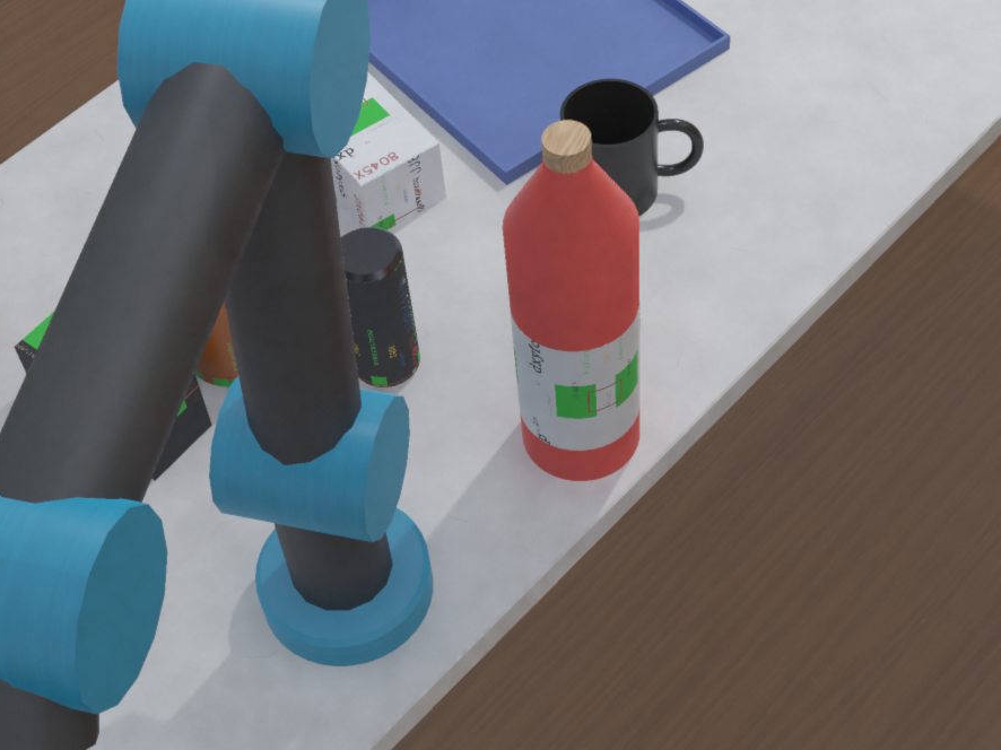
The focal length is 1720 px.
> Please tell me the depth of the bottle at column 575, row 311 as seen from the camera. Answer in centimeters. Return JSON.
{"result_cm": 110.5}
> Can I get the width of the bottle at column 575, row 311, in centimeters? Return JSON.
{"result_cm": 8.5}
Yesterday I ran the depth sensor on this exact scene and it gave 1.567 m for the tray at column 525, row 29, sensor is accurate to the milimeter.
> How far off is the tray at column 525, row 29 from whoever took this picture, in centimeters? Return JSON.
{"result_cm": 156.7}
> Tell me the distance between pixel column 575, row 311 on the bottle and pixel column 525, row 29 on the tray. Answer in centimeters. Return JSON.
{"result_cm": 52.9}
